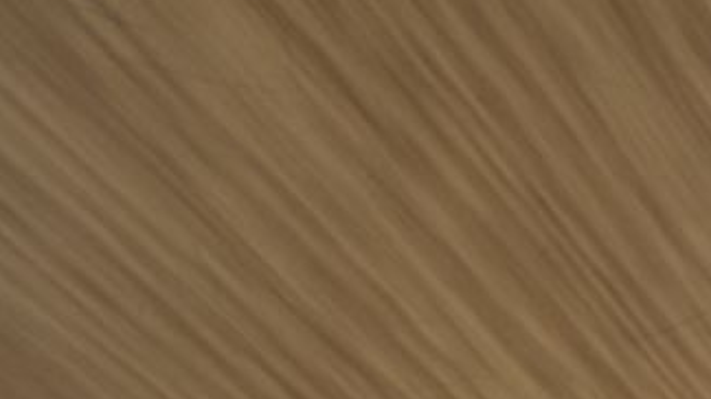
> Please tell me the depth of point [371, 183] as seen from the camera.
around 18.5 cm
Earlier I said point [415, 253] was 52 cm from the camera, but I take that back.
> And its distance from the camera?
around 19.2 cm
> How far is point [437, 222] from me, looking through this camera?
around 18.9 cm
